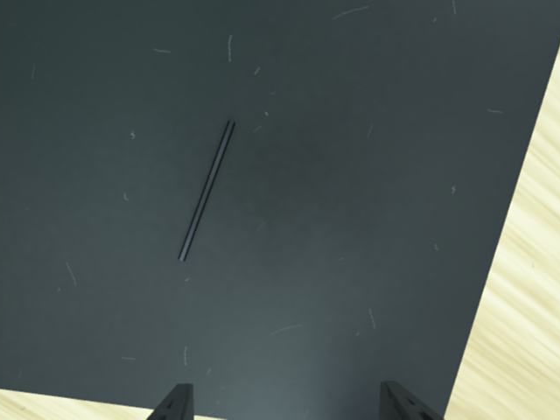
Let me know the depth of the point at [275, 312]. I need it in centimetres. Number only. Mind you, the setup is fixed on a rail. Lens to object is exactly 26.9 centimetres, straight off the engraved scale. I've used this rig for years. 26.9
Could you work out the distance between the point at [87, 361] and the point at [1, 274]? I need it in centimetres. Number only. 8
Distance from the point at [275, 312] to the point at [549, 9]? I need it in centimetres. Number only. 24.1
